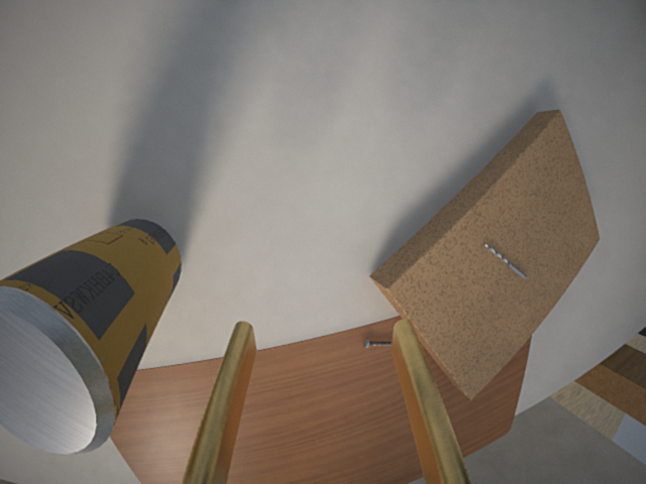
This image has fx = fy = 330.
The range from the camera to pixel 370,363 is 0.233 m.
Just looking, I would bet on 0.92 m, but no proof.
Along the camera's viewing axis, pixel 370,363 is 0.233 m out.
